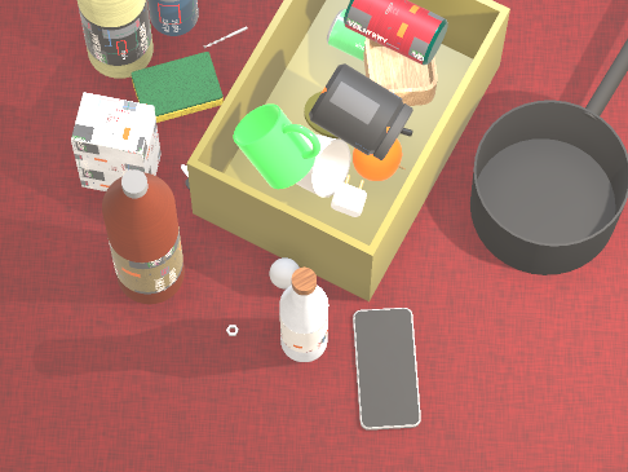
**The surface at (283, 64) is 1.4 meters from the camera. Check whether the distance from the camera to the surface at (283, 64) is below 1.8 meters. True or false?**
True.

